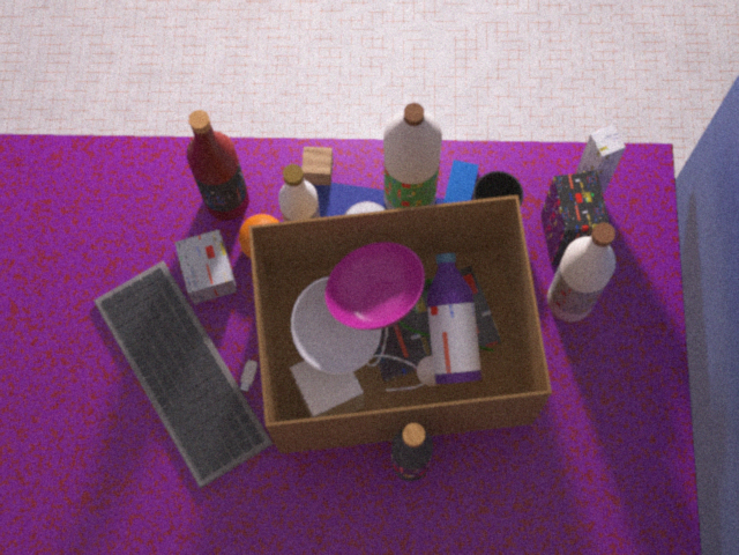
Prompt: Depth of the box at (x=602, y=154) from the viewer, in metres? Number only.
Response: 1.69

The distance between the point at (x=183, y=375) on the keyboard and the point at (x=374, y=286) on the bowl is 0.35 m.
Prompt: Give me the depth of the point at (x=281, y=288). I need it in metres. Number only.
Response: 1.83

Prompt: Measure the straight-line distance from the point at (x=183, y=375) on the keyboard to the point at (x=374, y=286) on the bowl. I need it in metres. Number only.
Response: 0.35

